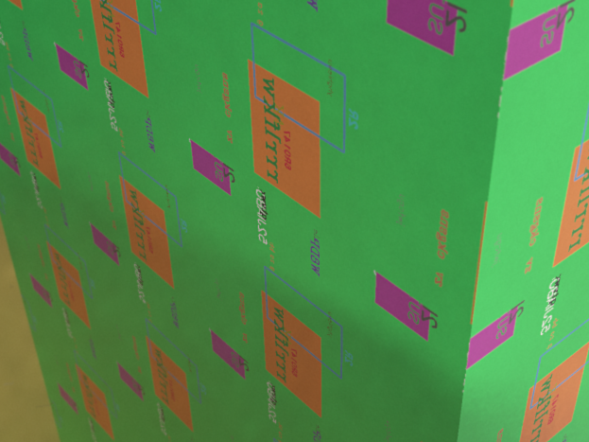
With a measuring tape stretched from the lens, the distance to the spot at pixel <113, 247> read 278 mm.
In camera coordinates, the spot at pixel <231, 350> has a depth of 245 mm.
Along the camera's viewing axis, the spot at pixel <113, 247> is 278 mm out.
